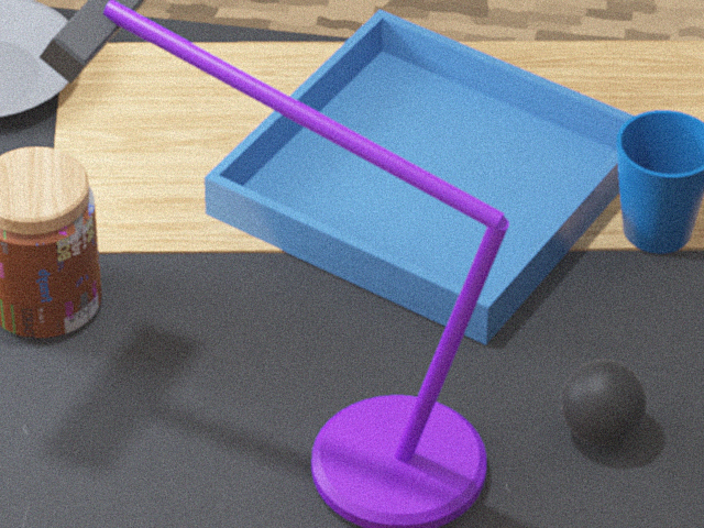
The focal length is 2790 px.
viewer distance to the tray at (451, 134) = 207 centimeters
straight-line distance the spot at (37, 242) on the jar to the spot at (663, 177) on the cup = 43 centimeters
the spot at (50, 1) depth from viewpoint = 350 centimeters
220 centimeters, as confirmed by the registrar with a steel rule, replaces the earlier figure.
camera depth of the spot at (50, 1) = 220 centimeters
